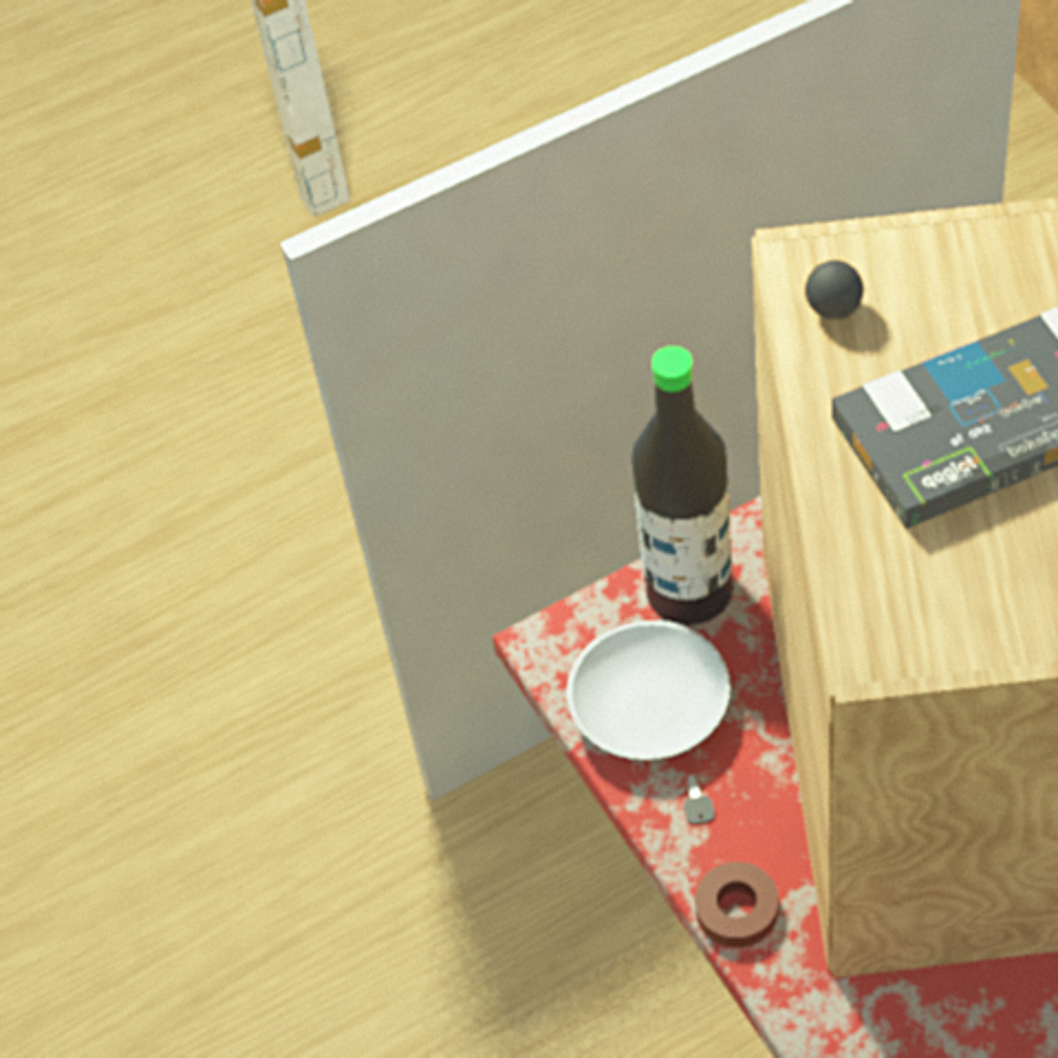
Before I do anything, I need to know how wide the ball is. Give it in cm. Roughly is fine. 4 cm.
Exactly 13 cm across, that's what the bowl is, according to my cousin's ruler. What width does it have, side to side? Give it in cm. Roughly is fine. 13 cm.
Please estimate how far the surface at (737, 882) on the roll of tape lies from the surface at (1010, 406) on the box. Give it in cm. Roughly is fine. 47 cm.
